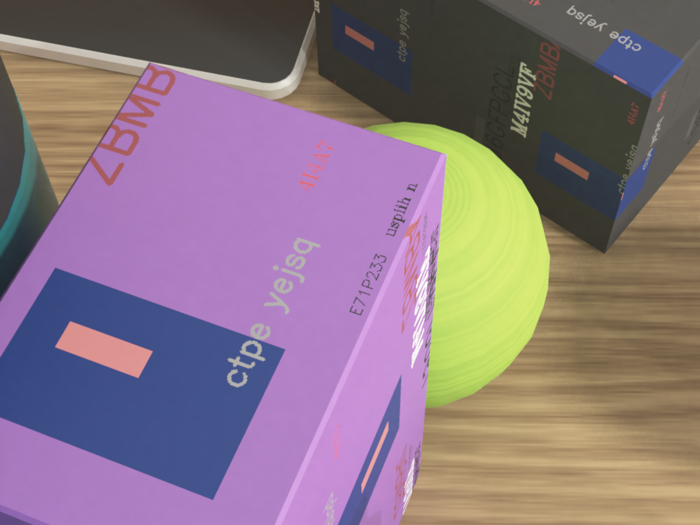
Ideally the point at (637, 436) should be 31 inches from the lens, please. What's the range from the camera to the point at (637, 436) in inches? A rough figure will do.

Around 14 inches.

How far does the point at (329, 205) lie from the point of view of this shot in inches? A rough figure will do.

Around 9 inches.

